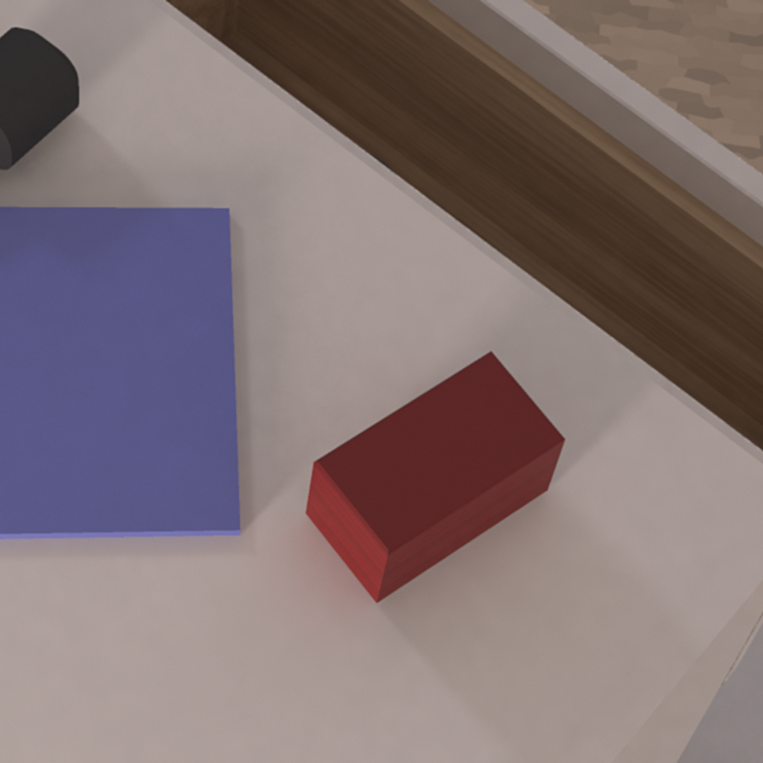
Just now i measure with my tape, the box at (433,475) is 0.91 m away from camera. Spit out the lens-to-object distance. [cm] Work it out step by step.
Distance = 91.0 cm, as given
There's nothing to calculate: the depth is 91.0 cm.
